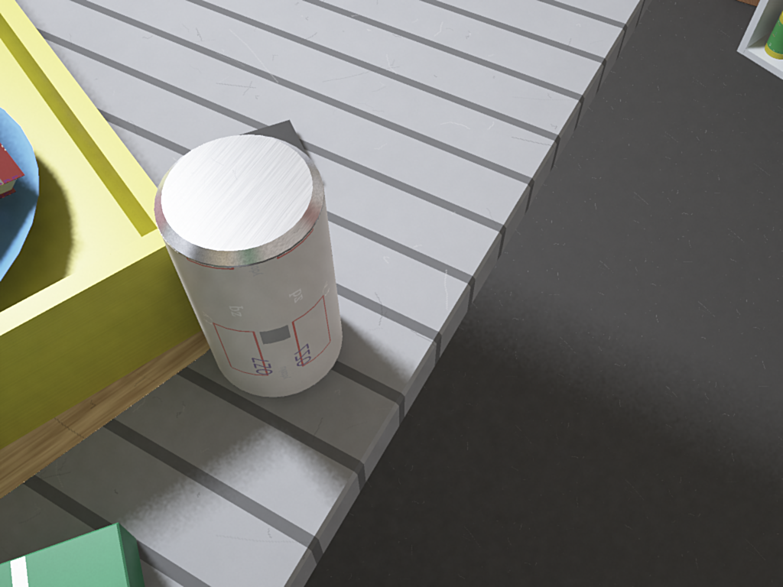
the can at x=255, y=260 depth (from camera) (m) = 0.28
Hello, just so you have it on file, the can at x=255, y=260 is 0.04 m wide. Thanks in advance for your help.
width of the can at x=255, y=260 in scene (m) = 0.04
